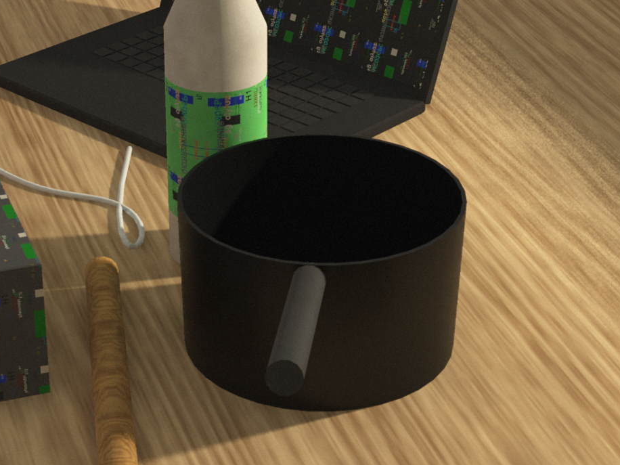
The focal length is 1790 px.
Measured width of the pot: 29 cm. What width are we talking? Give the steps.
Physical size = 29.0 cm (as stated)
There's nothing to calculate: the width is 29.0 cm.
